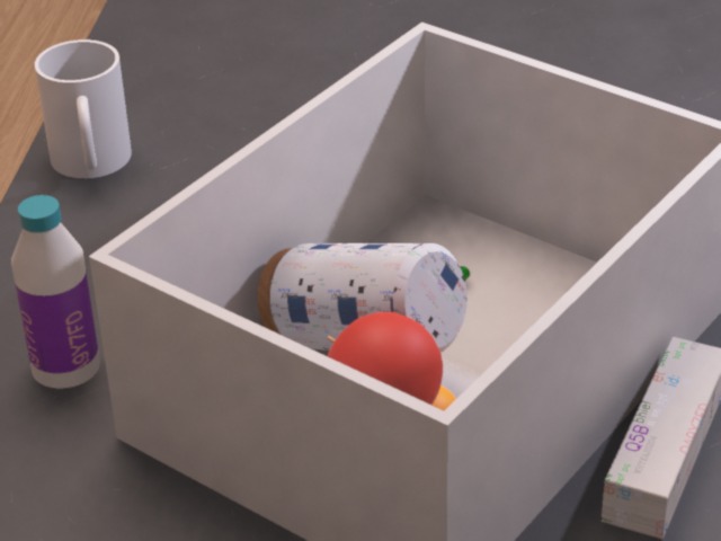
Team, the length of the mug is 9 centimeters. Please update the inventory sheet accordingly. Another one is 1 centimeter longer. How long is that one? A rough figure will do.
10 centimeters
